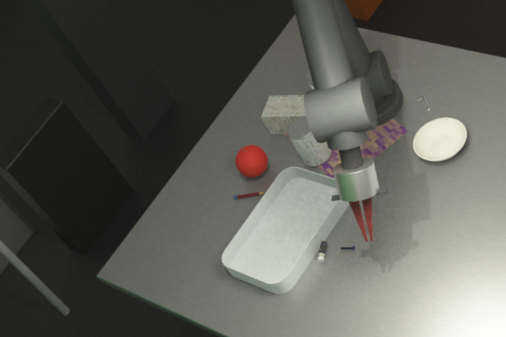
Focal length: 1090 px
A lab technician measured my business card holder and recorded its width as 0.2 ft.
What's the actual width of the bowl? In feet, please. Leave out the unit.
0.4
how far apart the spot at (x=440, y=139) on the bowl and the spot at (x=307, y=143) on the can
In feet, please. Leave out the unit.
1
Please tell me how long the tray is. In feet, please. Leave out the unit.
1
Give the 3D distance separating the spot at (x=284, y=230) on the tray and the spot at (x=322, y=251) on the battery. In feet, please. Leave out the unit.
0.4
